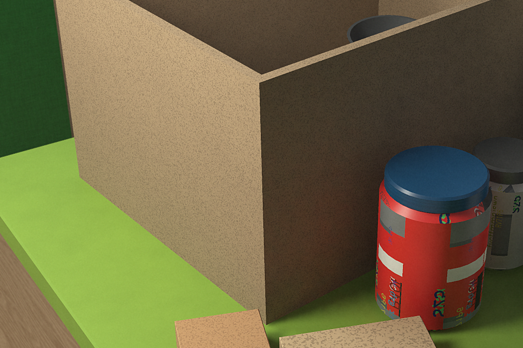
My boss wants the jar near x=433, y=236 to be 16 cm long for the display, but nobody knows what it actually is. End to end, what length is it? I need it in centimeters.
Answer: 14
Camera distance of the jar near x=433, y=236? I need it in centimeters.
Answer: 82
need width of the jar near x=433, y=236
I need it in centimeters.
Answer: 8.6
